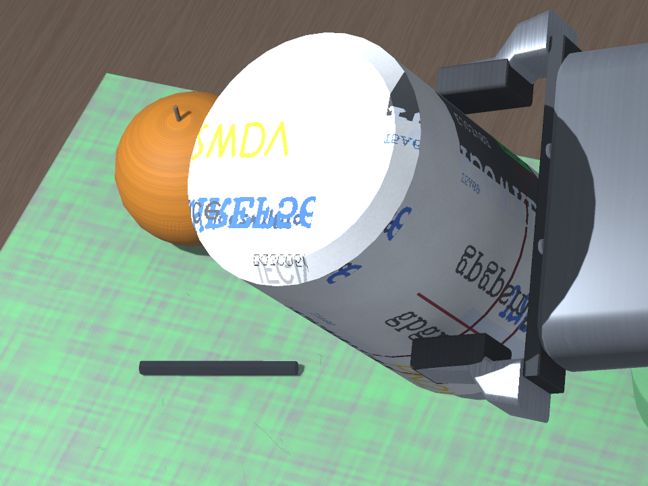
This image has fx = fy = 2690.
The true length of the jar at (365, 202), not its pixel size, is 12.7 cm.
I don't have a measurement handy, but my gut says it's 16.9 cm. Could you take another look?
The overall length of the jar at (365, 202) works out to 12.7 cm.
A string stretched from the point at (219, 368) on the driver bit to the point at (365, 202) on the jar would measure 52.6 cm.
